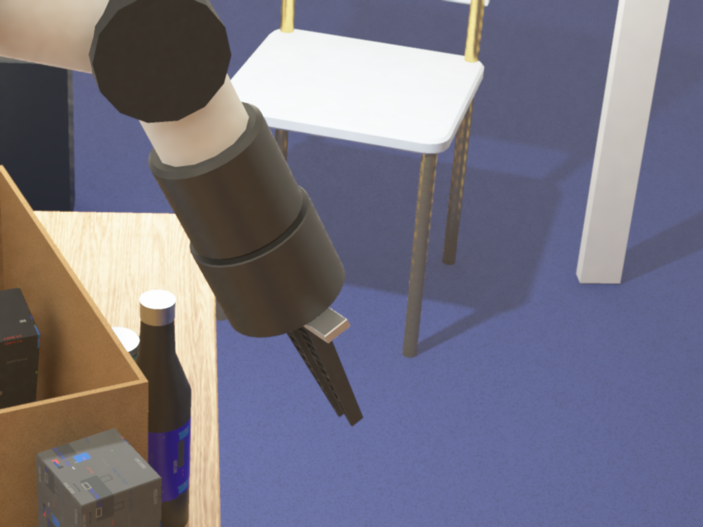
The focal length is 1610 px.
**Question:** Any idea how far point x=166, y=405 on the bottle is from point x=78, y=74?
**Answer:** approx. 2.87 m

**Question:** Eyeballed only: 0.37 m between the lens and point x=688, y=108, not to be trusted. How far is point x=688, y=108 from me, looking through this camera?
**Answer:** approx. 4.2 m

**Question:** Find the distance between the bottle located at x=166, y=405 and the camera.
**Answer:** approx. 1.37 m

